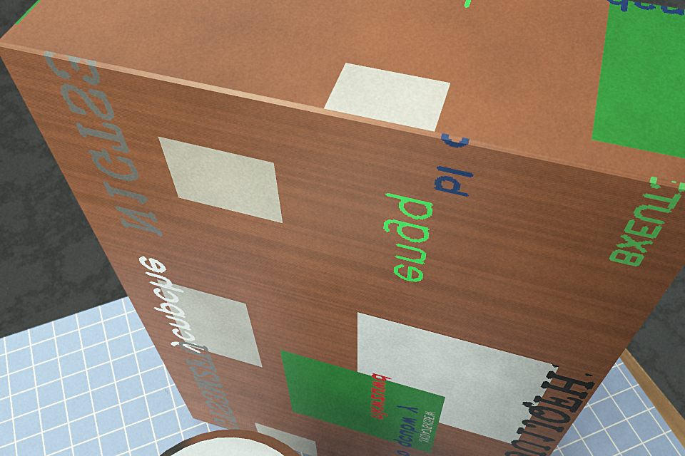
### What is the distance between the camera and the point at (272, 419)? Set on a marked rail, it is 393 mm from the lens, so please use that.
393 mm

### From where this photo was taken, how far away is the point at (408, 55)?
roughly 193 mm

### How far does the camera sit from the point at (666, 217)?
roughly 171 mm

